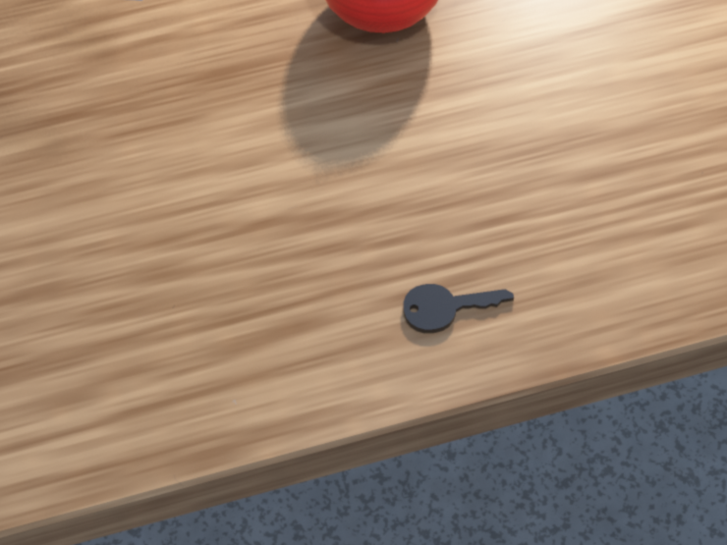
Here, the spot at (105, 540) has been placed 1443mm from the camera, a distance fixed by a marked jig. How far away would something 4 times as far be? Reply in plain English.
It works out to 5772mm.

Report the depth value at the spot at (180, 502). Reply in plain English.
Depth: 571mm.

